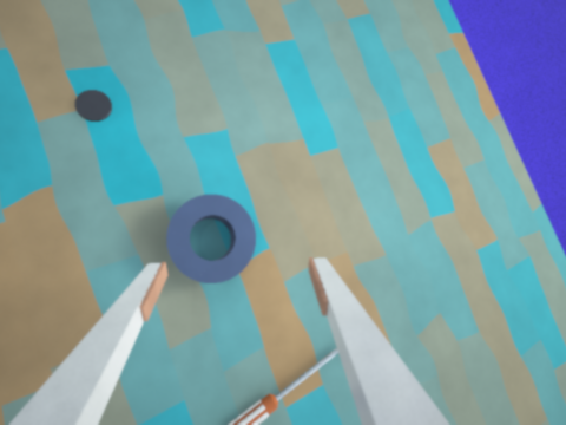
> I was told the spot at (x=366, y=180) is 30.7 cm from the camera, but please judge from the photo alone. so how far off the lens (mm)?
274
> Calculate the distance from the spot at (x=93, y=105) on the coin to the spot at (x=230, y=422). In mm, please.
246
